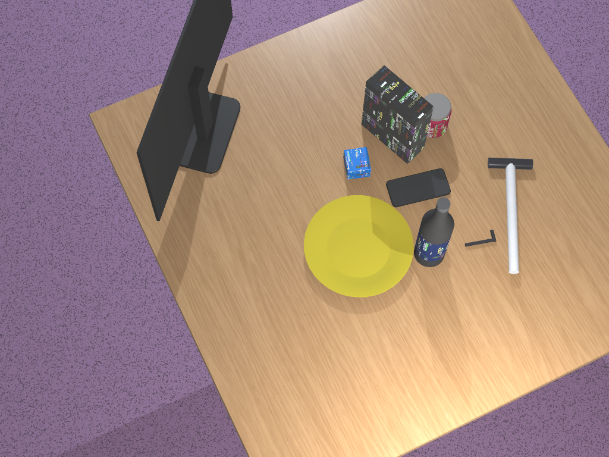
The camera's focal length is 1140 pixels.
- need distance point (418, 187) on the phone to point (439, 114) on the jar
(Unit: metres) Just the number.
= 0.19
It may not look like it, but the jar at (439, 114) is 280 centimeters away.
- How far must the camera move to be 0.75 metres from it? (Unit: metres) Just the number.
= 2.05
